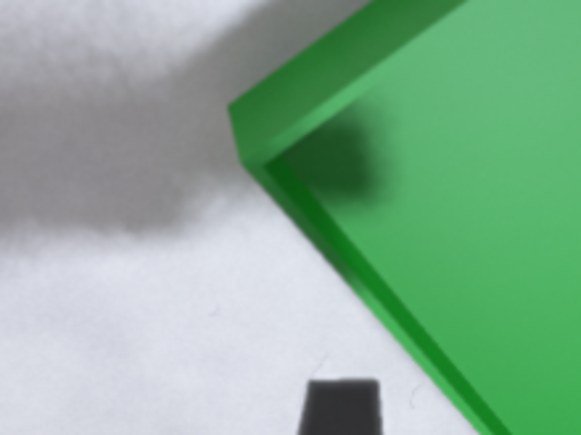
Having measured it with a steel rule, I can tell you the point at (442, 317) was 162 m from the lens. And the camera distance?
162 m can't be right. It looks like about 162 millimetres.

